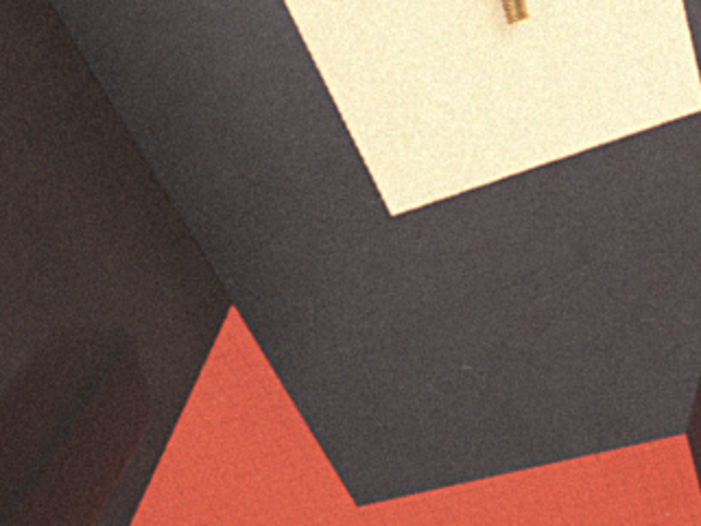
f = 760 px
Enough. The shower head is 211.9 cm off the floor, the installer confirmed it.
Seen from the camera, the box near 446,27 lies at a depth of 38.1 cm.
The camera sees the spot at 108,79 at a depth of 50.1 cm.
